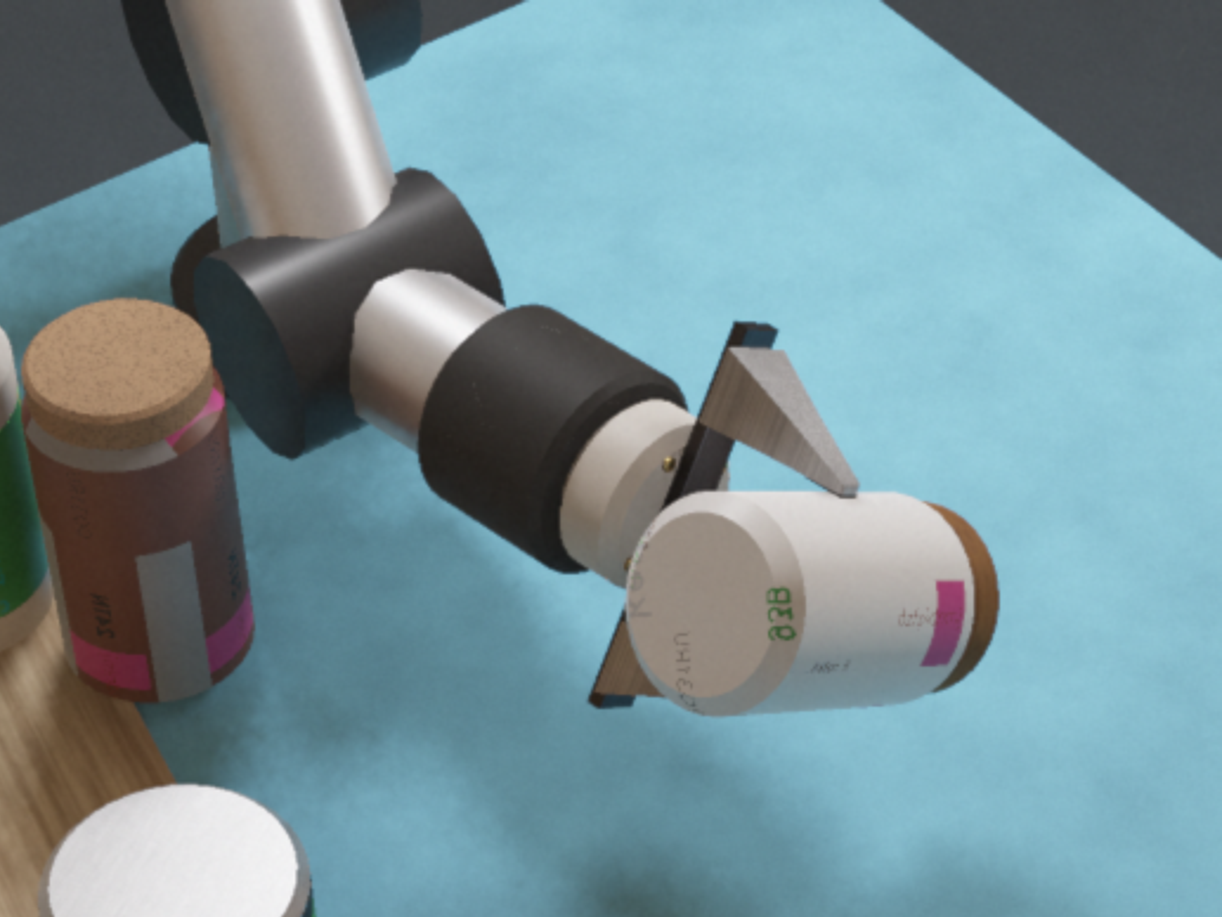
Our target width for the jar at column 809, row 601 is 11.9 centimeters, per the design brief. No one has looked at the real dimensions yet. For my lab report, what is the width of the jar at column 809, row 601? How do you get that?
Depth ≈ 108.0 cm
Opposite edges: (813, 492), (813, 710)
Apparent span = 710 − 492 = 218 px
Focal length ≈ 3680 px
True span = depth × apparent span / focal length = 108.0 × 218 / 3680 = 6.4 cm
